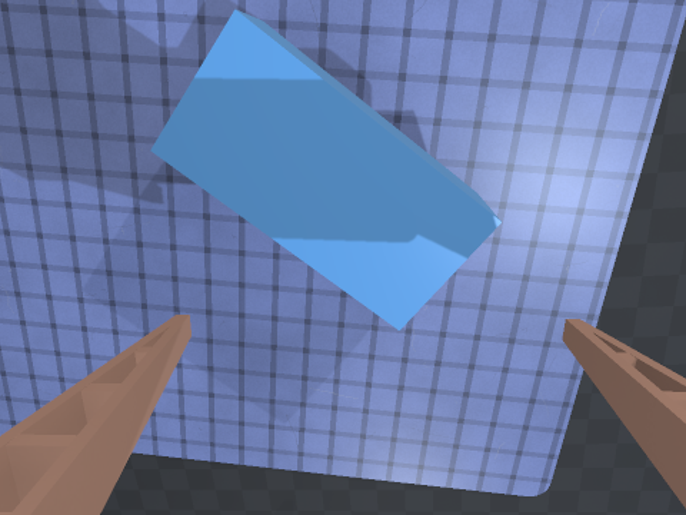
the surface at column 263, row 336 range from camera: 24 centimetres
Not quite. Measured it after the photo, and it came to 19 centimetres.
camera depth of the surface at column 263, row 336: 19 centimetres
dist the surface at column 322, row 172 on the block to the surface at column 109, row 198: 8.7 centimetres
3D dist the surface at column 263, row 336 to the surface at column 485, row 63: 12.1 centimetres
